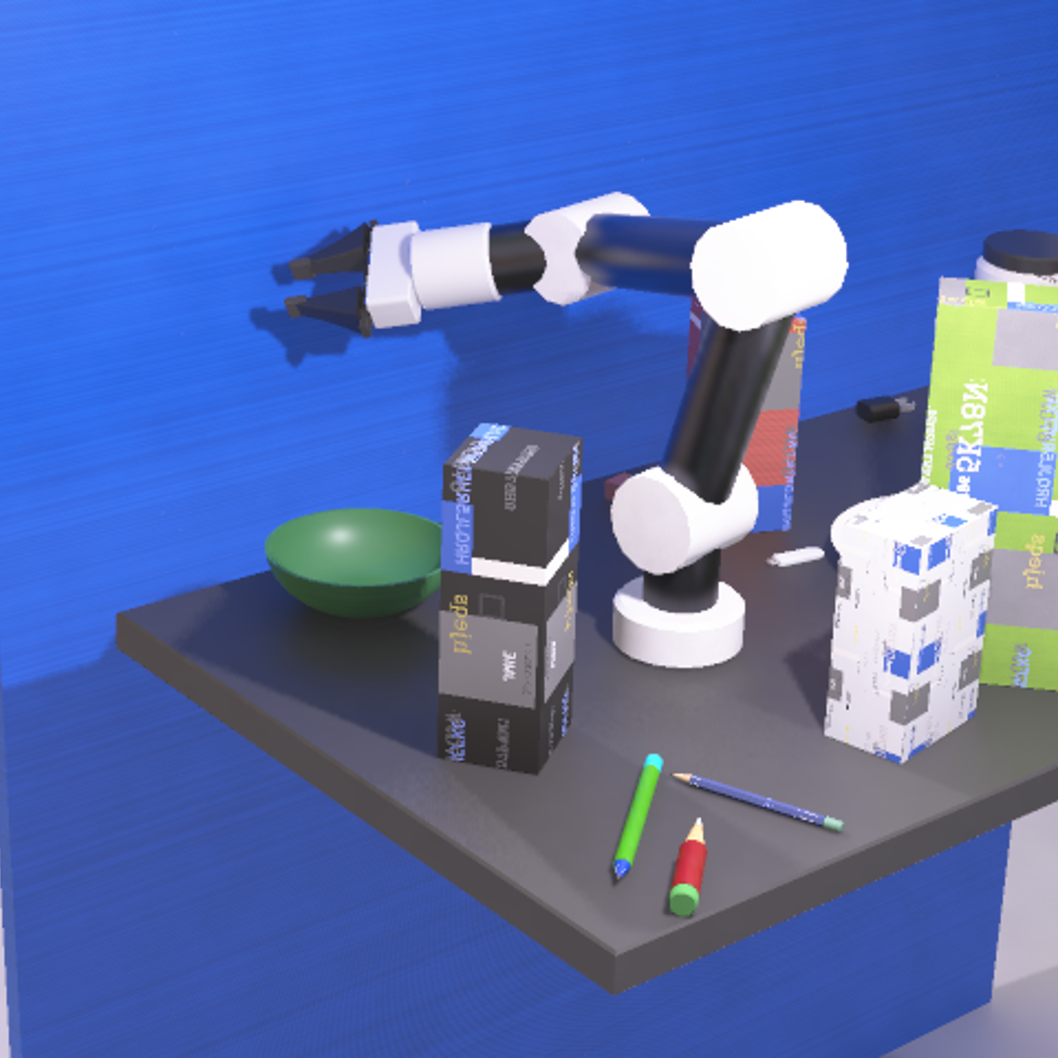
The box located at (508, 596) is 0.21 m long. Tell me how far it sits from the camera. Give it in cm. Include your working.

Physical size = 21.0 cm (your figure)
Opposite edges: (500, 768), (514, 429)
Size in pixels = √((514 − 500)² + (768 − 429)²) = 339 px
Focal length ≈ 2670 px
Depth = focal length × physical size ÷ size in pixels = 2670 × 21.0 ÷ 339 = 165.4 cm
